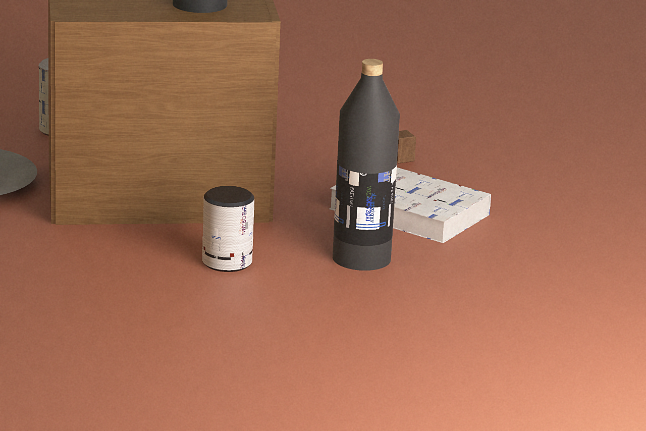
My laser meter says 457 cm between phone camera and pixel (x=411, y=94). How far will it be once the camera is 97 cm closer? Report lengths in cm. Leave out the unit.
360

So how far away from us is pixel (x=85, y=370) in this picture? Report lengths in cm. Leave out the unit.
338

